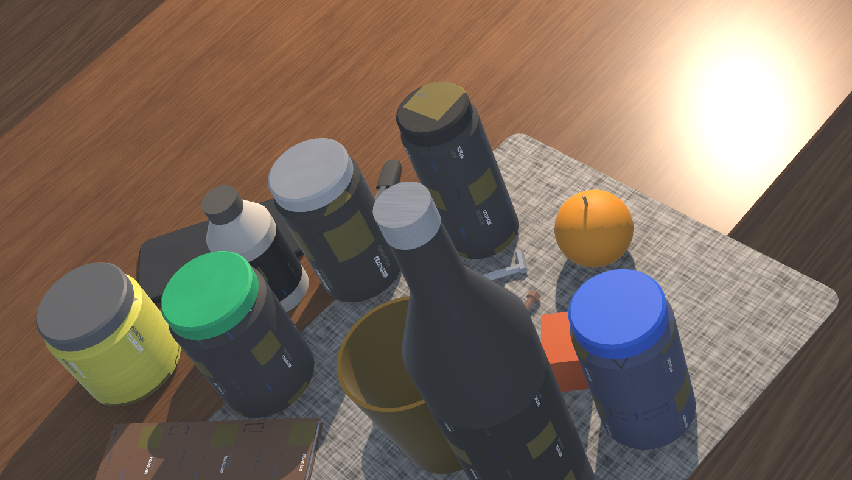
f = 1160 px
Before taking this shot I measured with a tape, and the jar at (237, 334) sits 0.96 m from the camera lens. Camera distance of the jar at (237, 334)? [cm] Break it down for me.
Depth = 96.0 cm (your figure)
No estimate is needed, so the answer is 96.0 cm.
